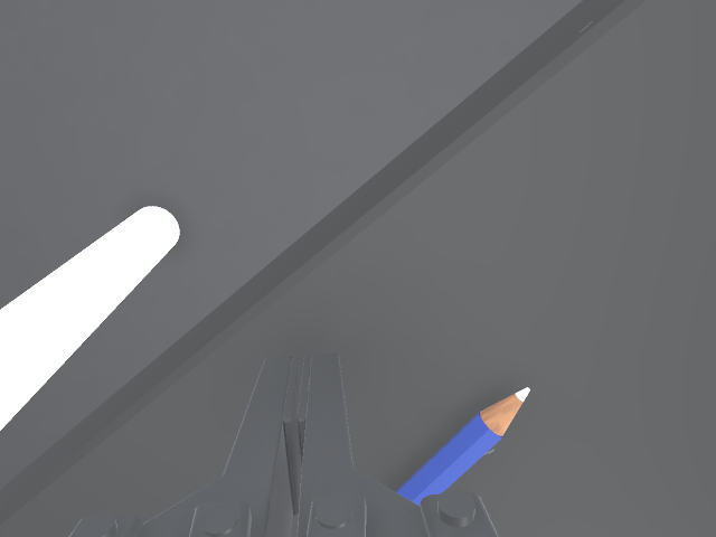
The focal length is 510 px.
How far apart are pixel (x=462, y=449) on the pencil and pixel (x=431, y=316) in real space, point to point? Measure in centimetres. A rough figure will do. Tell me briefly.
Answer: Close to 3 cm.
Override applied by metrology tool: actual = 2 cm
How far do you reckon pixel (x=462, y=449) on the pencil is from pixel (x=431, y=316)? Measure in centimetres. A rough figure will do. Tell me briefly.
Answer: 2 cm
